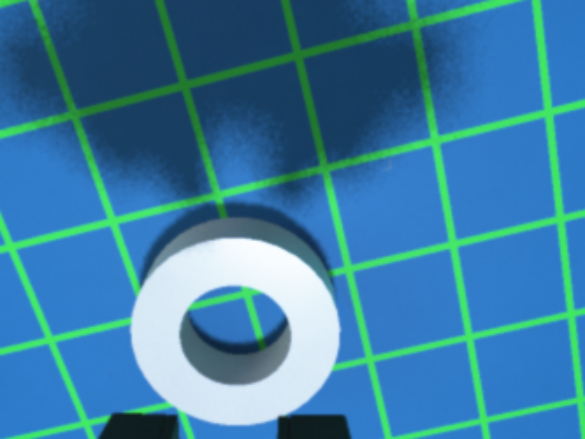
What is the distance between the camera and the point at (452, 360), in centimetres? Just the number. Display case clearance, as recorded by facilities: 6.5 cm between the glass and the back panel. 22.5
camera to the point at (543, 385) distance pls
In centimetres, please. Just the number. 22.8
